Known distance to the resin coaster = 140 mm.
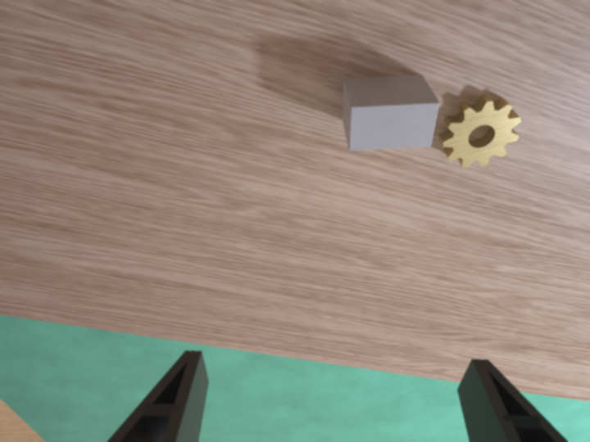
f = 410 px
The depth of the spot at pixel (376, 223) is 251 mm.
